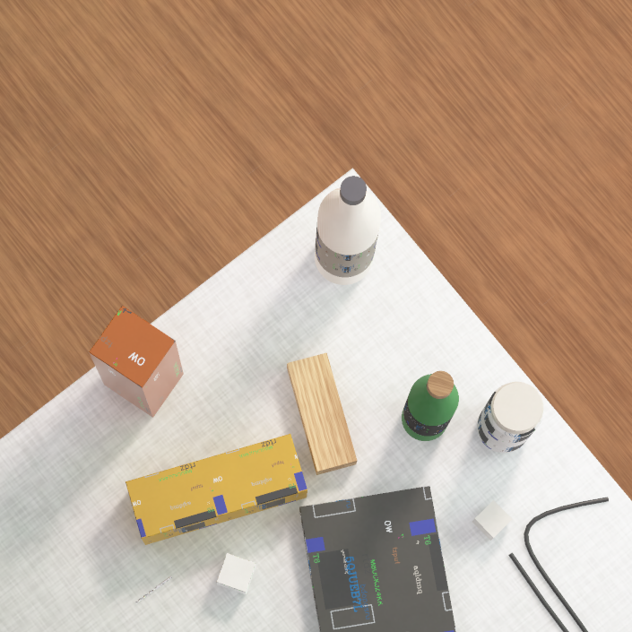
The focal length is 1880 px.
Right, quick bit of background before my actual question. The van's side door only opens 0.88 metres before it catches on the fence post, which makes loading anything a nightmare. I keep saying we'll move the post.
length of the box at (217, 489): 0.21 metres
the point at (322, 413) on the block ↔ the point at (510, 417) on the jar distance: 0.25 metres
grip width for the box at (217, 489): 0.08 metres
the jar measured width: 0.06 metres
